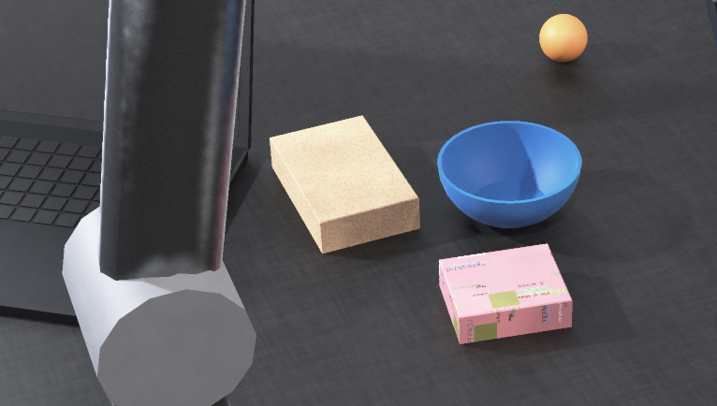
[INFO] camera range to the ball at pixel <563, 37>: 1.62 metres
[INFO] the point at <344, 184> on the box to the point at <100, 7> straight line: 0.27 metres
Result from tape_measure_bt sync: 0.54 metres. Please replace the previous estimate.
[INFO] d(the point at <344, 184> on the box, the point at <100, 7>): 0.54 metres
